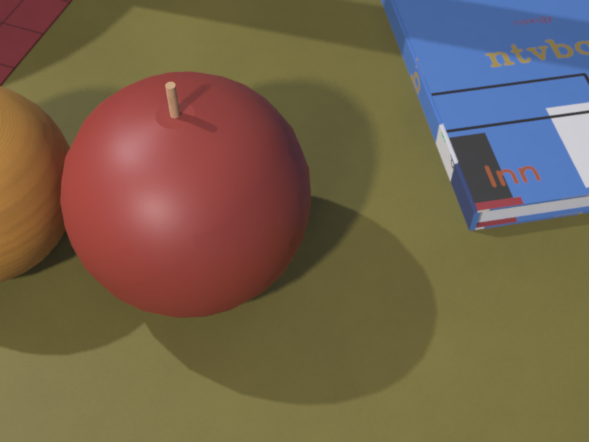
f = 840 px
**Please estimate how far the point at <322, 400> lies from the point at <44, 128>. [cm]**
11 centimeters

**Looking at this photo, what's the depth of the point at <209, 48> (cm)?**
32.3 centimeters

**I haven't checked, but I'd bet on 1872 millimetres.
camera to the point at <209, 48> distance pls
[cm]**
32.3 centimeters

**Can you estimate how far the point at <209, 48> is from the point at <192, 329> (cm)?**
12.3 centimeters

